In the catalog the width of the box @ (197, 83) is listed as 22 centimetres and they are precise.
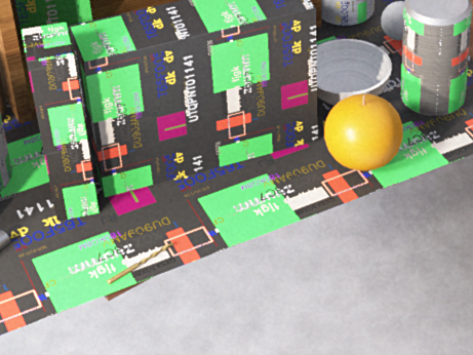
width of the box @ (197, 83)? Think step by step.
Actual span ~ 22.0 cm (from the question)
There's nothing to calculate: the width is 22.0 cm.
